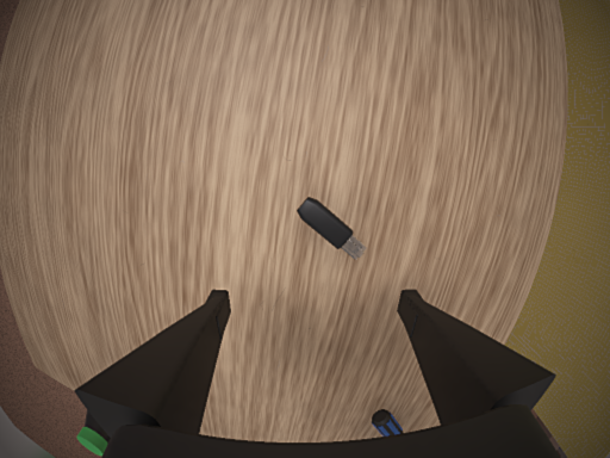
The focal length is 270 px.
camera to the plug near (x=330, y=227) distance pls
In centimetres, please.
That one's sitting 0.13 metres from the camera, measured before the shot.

The camera is separated from the plug near (x=330, y=227) by 13 centimeters.

